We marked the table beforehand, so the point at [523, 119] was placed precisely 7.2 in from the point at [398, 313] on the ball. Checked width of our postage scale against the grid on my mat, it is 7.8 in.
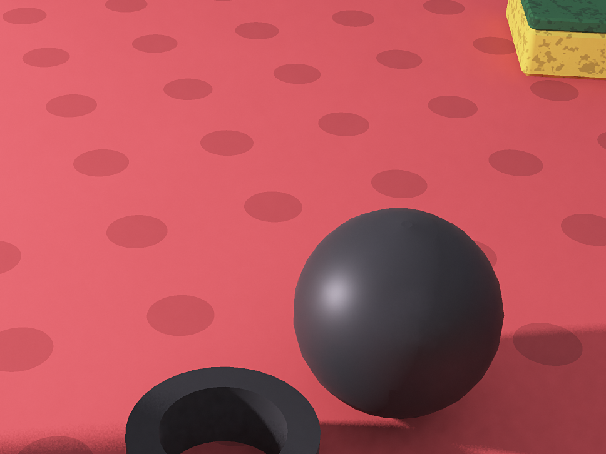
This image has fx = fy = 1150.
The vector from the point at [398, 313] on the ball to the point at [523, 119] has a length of 7.2 in.
